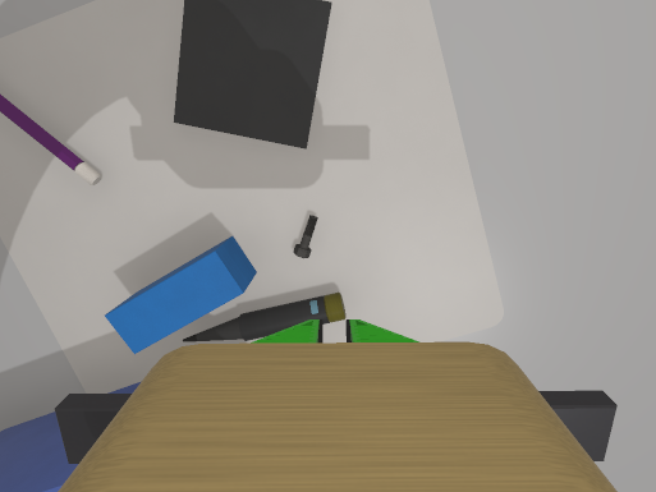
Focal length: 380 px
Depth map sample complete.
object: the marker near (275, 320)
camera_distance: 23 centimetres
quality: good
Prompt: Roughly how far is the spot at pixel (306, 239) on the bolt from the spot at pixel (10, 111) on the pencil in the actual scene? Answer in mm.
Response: 179 millimeters

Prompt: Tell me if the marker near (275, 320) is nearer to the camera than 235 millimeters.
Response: Yes

